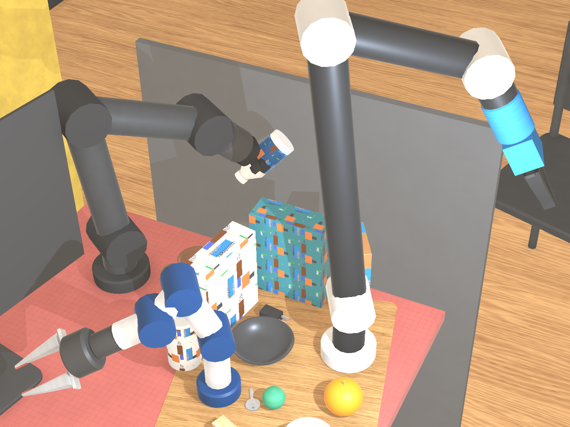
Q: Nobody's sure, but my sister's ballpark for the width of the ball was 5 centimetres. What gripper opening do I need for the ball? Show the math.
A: Depth ≈ 180.7 cm
Edge pixels: (262, 397), (285, 397)
Span in pixels = 285 - 262 = 23 px
Focal length ≈ 990 px
Actual span = depth × span in pixels / focal length = 180.7 × 23 / 990 = 4.2 cm
